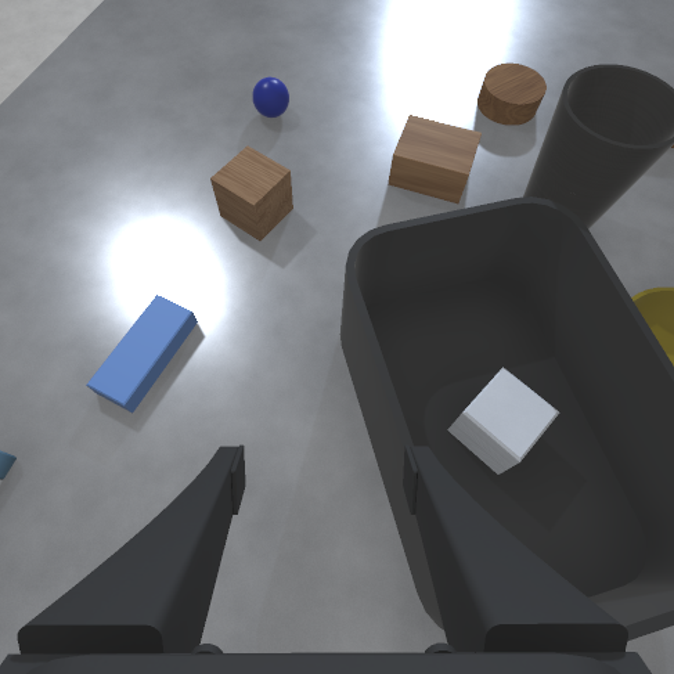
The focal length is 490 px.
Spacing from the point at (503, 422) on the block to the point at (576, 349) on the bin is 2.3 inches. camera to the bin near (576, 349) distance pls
9 inches
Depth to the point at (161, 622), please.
2.2 inches
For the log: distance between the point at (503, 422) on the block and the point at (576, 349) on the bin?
2.3 inches
